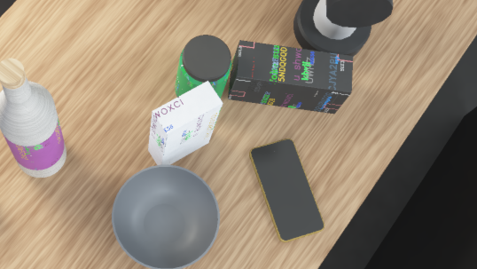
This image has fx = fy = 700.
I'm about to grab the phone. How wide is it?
7 centimeters
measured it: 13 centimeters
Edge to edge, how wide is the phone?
13 centimeters
